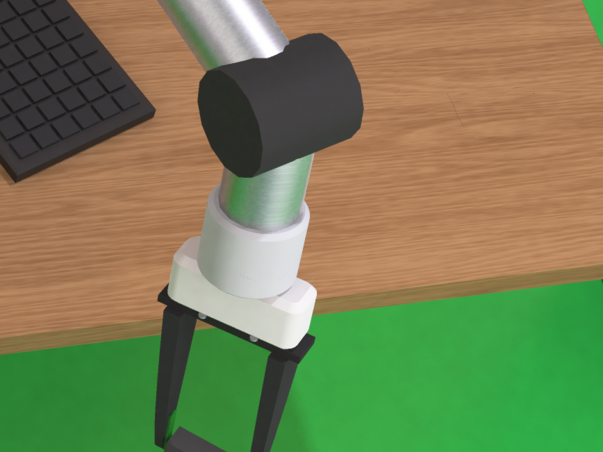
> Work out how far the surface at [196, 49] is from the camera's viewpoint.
About 45.7 inches from the camera.
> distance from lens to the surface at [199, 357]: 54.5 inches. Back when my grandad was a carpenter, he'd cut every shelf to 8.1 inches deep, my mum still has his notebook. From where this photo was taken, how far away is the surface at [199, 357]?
That's given as 54.5 inches.
